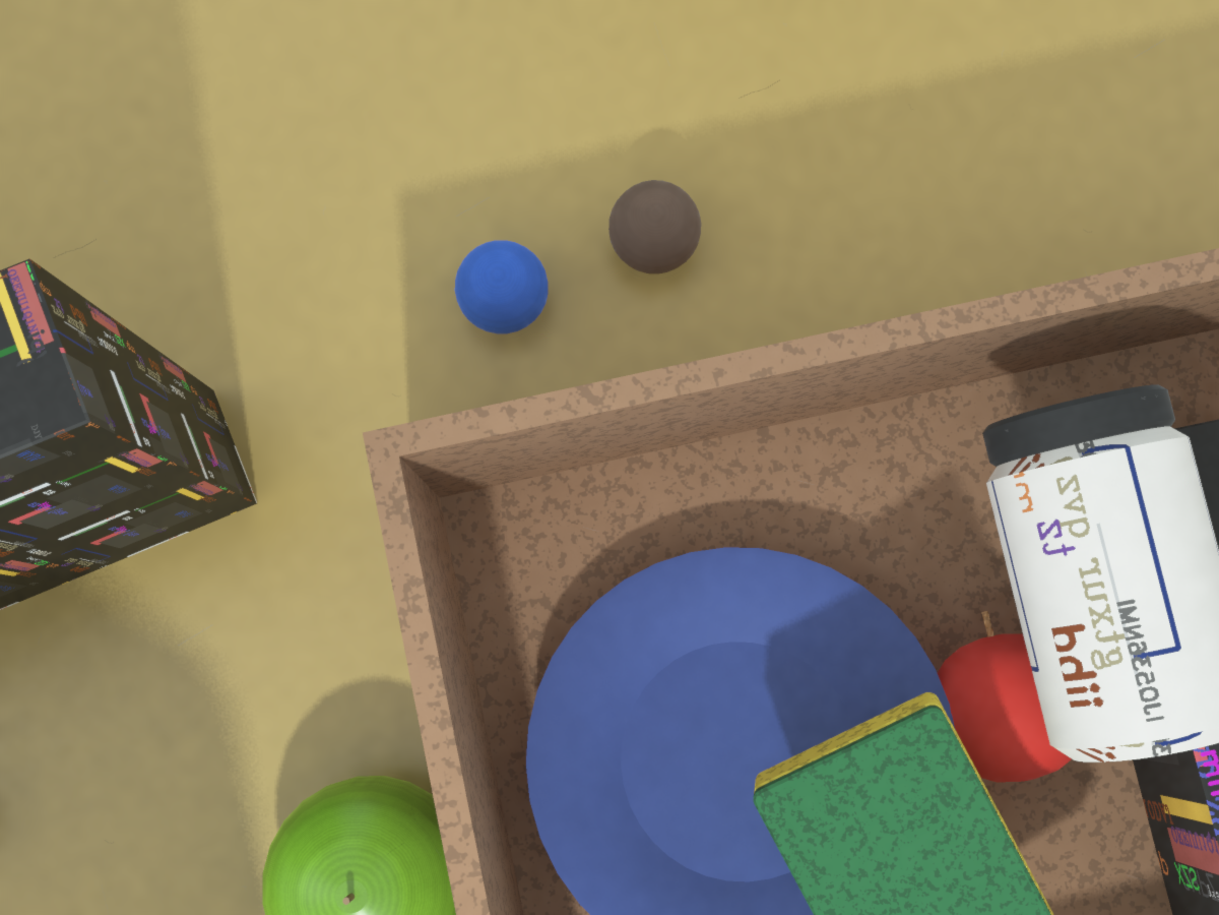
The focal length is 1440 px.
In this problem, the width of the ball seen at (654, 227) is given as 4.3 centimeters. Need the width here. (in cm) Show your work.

Actual span = 4.3 cm (as stated)
So the width is 4.3 cm.
